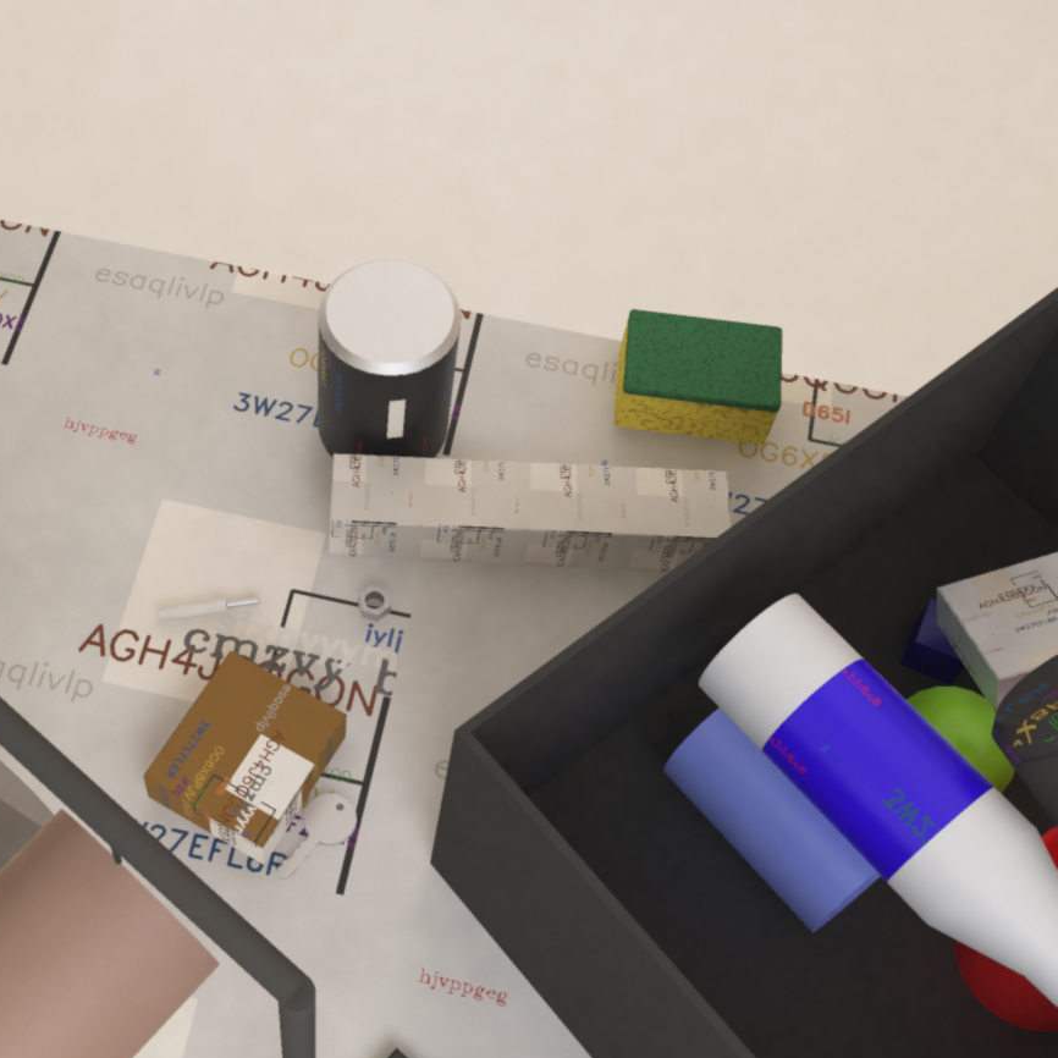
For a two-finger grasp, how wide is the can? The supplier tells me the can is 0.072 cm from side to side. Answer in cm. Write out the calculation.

0.072 cm can't be right, so I'll go by the picture.
Distance ≈ 87.6 cm
Edges: (318, 358), (456, 358)
Size in pixels = 456 - 318 = 138 px
Focal length ≈ 1690 px
Real size = distance × size in pixels / focal length = 87.6 × 138 / 1690 = 7.2 cm
